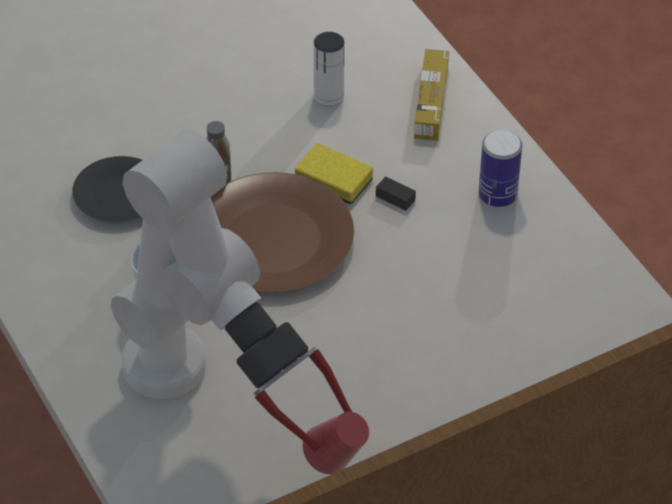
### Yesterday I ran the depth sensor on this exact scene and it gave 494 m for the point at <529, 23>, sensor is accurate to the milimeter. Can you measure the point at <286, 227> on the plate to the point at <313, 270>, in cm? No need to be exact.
11 centimeters

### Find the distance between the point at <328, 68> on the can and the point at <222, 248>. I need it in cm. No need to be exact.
71 centimeters

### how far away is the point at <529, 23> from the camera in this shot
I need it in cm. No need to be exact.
I think there's been a mix-up: it looks like 494 centimeters, not 494 m.

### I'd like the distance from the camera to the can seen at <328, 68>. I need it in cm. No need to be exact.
356 centimeters

